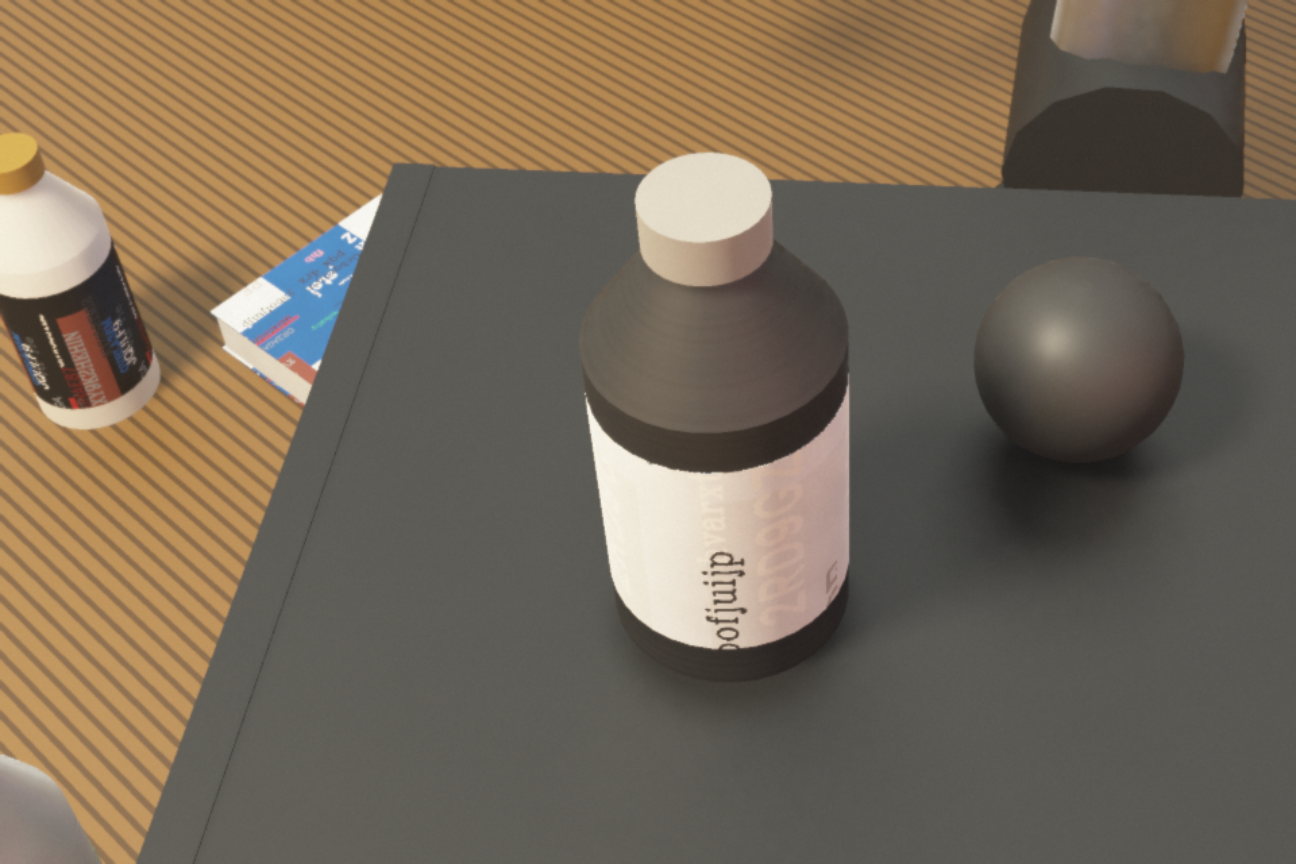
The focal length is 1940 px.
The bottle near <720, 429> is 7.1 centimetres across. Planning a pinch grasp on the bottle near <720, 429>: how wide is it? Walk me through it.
Actual size ≈ 7.1 cm (your figure)
Answer: 7.1 cm
